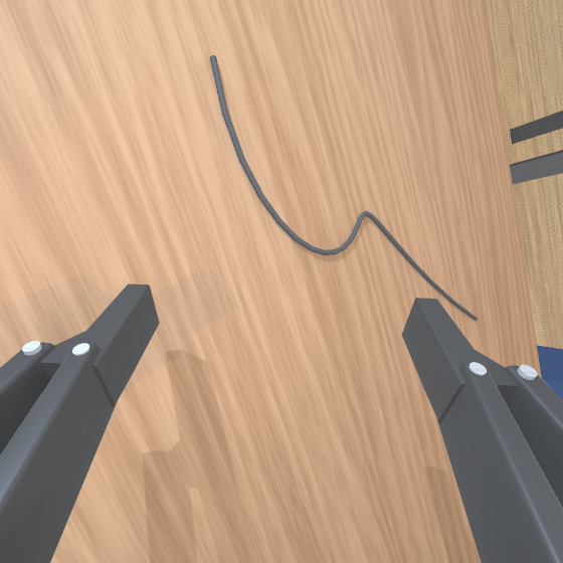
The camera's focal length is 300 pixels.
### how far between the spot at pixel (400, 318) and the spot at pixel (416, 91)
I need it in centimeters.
roughly 19 centimetres

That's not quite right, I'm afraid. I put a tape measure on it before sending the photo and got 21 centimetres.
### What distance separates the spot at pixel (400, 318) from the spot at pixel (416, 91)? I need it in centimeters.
21 centimetres

